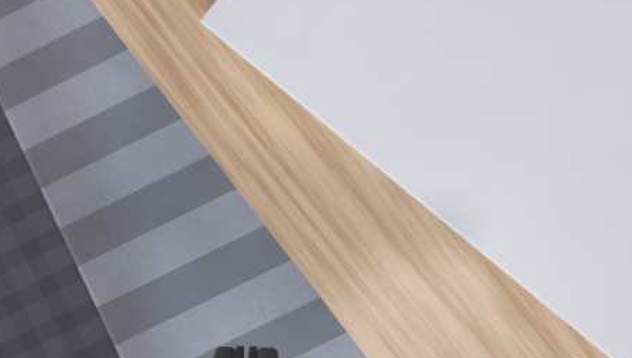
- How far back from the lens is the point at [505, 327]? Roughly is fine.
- 33 cm
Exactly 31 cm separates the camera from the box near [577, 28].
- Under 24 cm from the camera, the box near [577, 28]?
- no
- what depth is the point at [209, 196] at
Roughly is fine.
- 36 cm
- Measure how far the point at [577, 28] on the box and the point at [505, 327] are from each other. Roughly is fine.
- 12 cm
